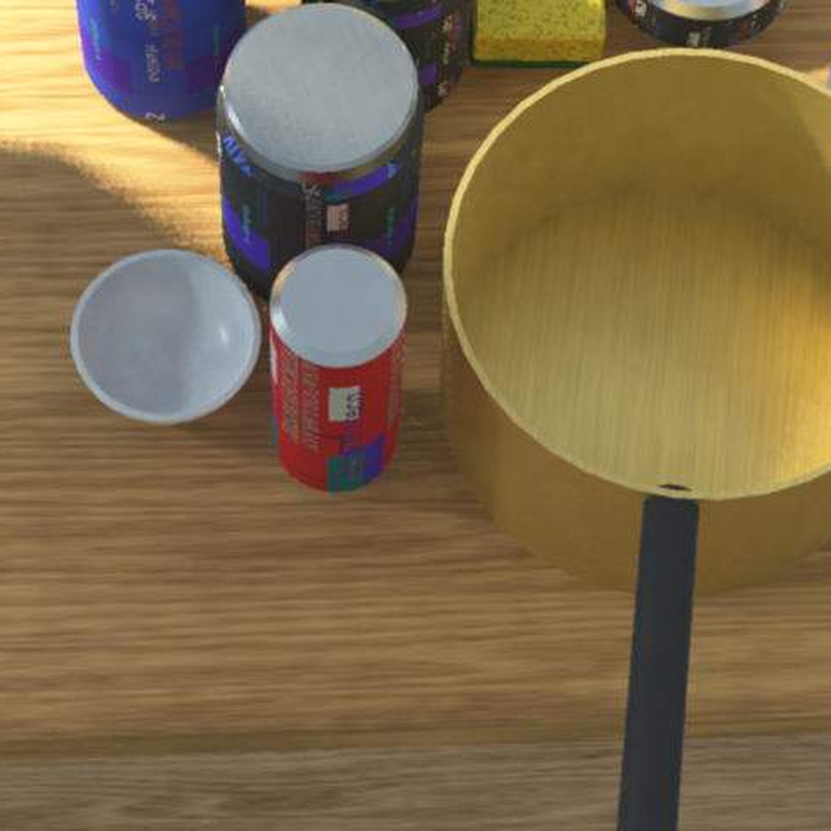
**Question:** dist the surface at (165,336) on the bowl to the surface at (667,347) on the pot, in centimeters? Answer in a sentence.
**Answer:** The surface at (165,336) on the bowl and the surface at (667,347) on the pot are 21.7 cm apart.

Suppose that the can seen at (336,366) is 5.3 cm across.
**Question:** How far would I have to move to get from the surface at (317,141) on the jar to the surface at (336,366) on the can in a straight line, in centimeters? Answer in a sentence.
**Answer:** As the crow flies, the surface at (317,141) on the jar to the surface at (336,366) on the can is 10.3 cm.

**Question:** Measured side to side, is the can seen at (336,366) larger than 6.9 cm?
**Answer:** No

